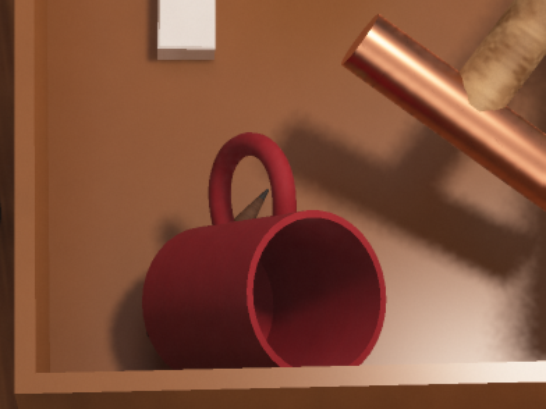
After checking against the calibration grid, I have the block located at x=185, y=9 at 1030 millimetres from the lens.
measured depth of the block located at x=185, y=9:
1030 millimetres
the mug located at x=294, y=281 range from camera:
952 millimetres
